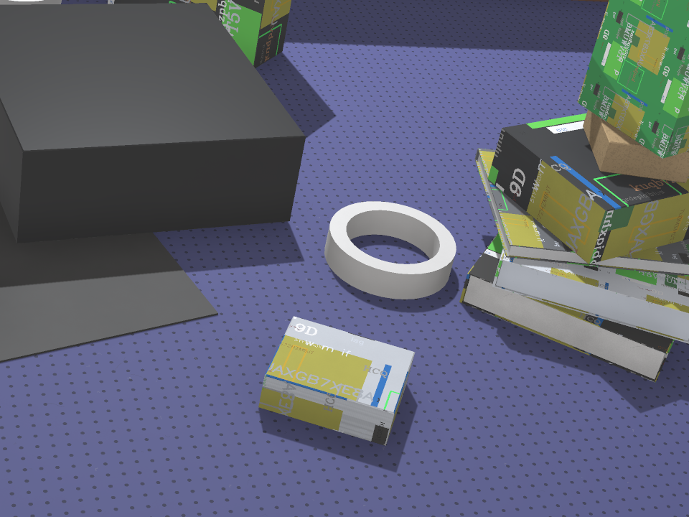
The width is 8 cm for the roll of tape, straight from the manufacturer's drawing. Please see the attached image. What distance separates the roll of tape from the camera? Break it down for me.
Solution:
Physical size = 8.0 cm (from the question)
Edge pixels: (327, 234), (451, 265)
Size in the image = √((451 - 327)² + (265 - 234)²) = 128 px
Focal length ≈ 1400 px
Distance = focal length · physical size / size in the image = 1400 · 8.0 / 128 = 87.5 cm
